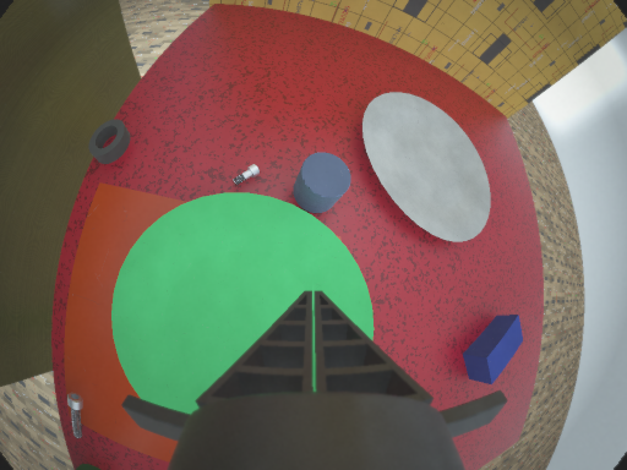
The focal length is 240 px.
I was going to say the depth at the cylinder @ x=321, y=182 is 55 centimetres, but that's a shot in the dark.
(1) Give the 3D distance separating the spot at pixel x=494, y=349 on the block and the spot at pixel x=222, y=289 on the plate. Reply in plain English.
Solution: The Euclidean distance from the spot at pixel x=494, y=349 on the block to the spot at pixel x=222, y=289 on the plate measures 32 centimetres.
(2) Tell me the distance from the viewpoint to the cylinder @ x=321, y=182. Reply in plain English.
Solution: Along the camera's viewing axis, the cylinder @ x=321, y=182 is 20 centimetres out.
